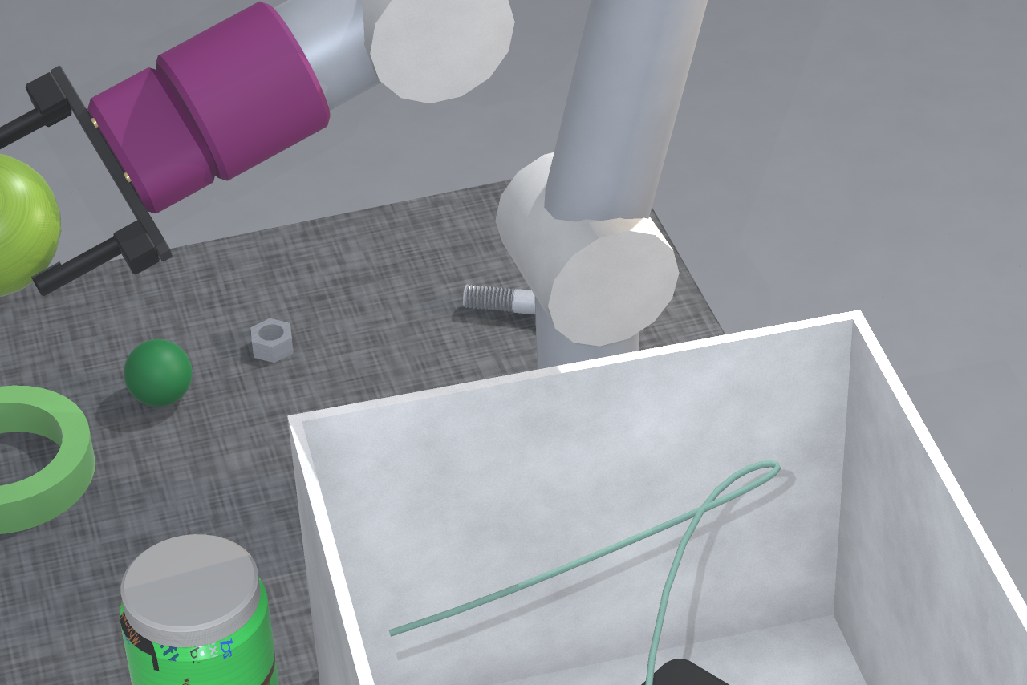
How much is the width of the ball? Close to 4 centimeters.
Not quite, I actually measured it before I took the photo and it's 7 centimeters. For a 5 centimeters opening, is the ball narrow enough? no
